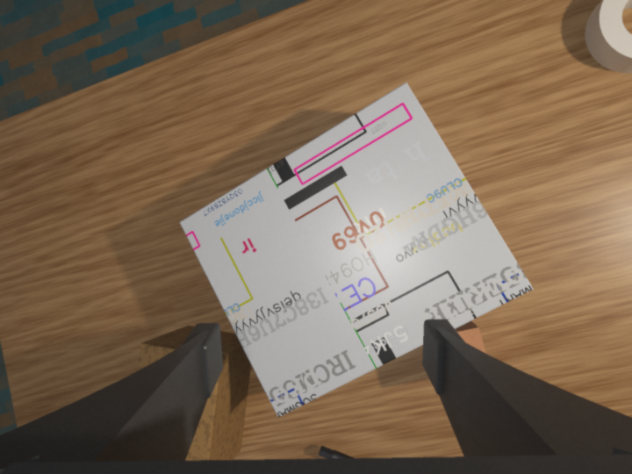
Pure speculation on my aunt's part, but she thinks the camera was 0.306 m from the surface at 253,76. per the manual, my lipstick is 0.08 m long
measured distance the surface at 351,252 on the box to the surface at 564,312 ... 0.157 m
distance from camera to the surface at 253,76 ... 0.315 m
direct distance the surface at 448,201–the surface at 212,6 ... 1.419 m
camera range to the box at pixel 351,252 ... 0.234 m
